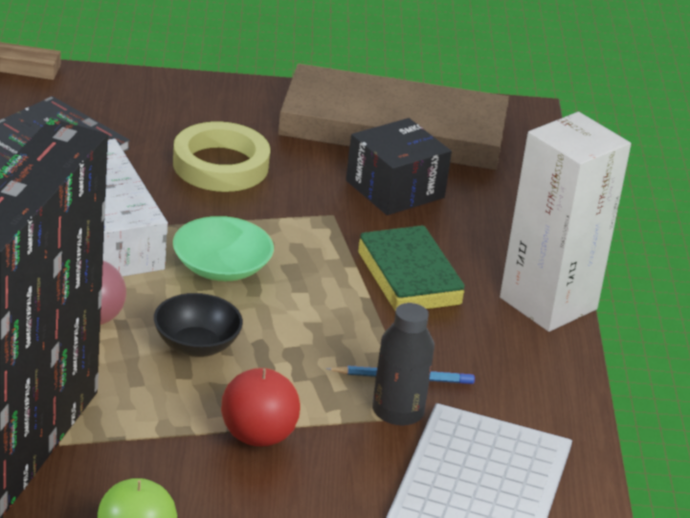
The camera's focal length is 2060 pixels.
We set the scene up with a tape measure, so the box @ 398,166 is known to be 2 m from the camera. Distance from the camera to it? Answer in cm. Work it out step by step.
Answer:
Distance from the camera = 200.0 cm (given)
There's nothing to calculate: the depth is 200.0 cm.
